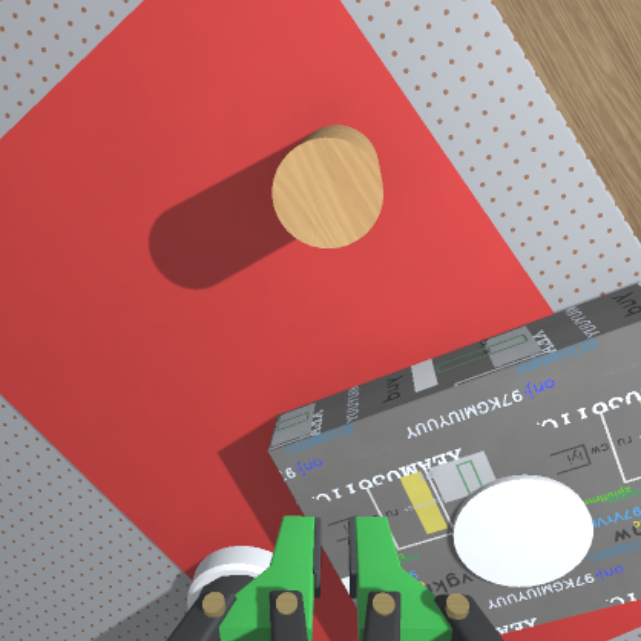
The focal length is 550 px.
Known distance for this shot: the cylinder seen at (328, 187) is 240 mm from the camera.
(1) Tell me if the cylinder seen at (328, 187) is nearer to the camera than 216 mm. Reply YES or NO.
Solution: NO
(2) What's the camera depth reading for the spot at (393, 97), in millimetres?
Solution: The camera sees the spot at (393, 97) at a depth of 300 mm.
